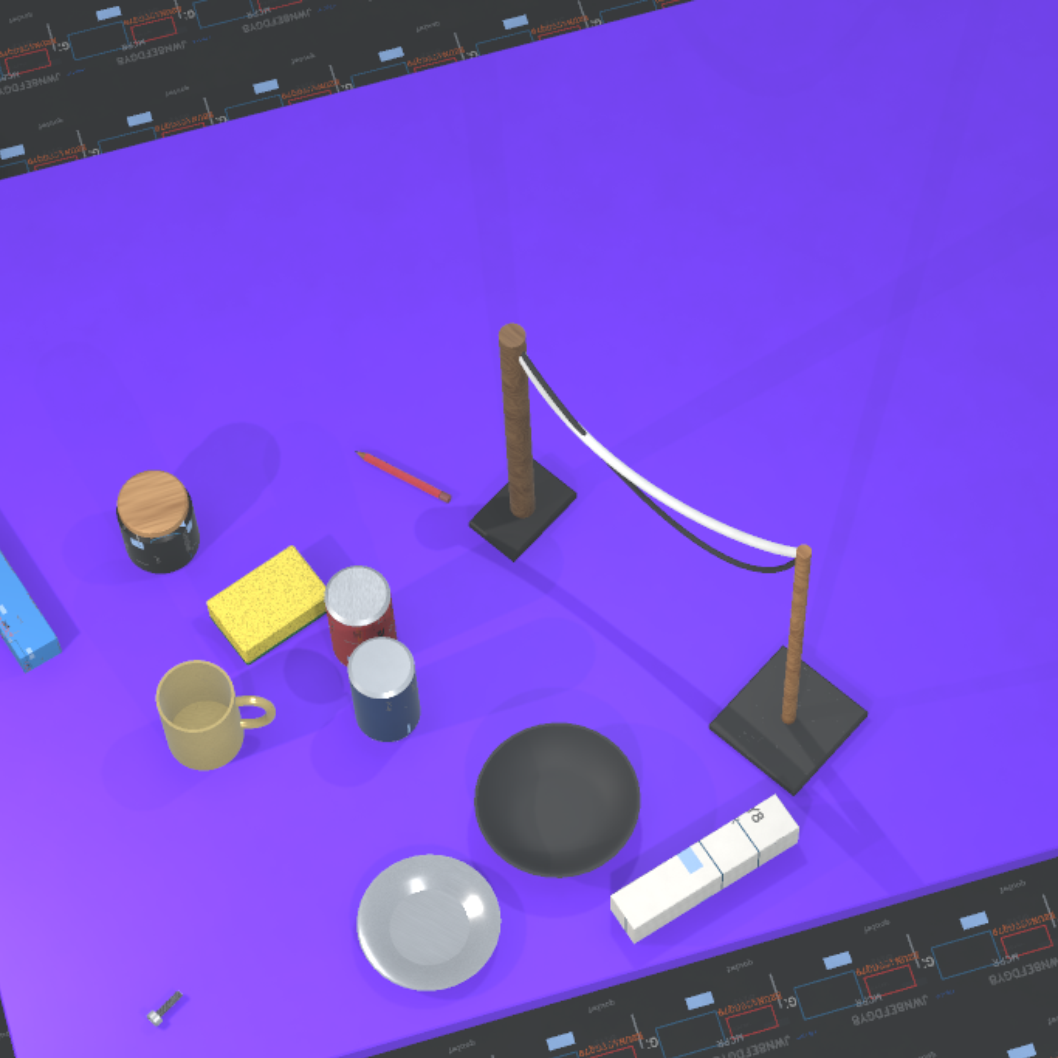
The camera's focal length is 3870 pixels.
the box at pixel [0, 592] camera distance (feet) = 12.9
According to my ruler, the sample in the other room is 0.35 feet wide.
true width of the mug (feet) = 0.3
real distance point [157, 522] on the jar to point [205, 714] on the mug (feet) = 0.7
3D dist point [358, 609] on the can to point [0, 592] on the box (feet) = 1.3
